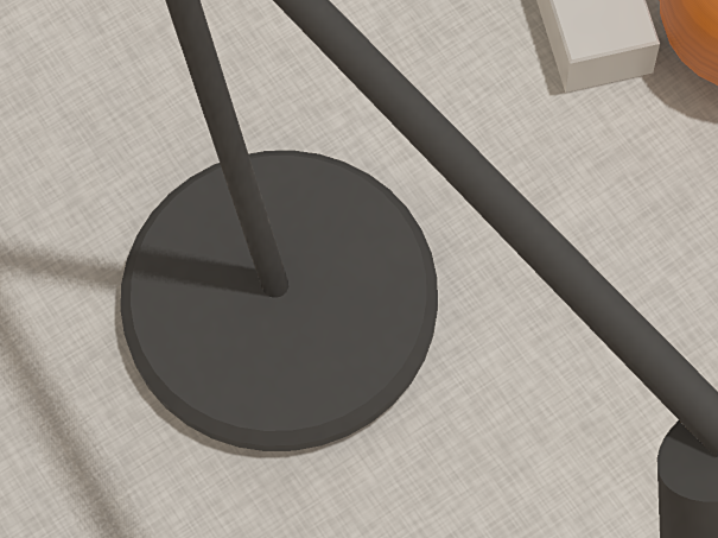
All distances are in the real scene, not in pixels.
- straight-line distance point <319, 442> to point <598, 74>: 21.6 cm
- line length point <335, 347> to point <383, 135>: 11.4 cm
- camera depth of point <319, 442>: 90.2 cm
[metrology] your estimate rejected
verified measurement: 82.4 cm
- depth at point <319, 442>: 82.4 cm
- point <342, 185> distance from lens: 85.8 cm
